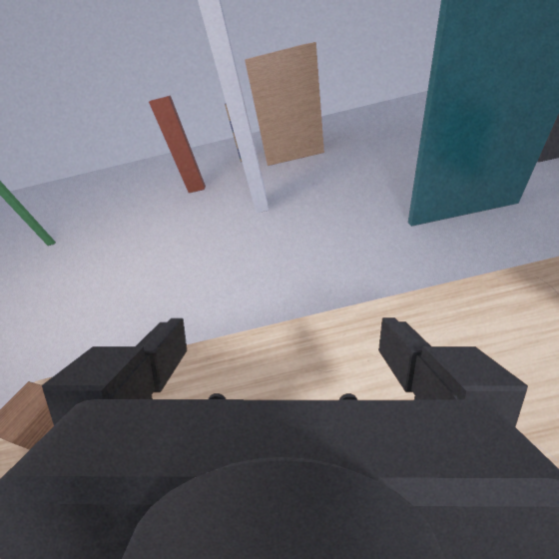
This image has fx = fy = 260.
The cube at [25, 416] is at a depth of 6.9 inches.
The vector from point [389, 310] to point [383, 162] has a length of 93 inches.
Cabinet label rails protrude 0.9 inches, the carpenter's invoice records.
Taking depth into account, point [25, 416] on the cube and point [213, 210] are 83.2 inches apart.
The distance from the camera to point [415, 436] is 2.1 inches.
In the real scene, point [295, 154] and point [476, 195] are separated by 68.6 inches, point to point.
